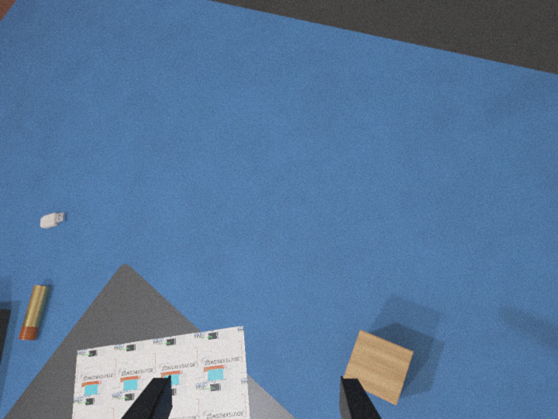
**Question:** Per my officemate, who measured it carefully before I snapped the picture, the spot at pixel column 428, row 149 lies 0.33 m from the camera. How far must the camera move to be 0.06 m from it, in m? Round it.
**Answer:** 0.27 m

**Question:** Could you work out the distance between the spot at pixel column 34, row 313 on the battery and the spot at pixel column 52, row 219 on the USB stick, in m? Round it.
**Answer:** 0.09 m

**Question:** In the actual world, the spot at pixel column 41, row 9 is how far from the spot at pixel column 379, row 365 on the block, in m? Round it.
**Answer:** 0.62 m

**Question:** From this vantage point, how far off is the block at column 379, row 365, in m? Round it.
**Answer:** 0.25 m

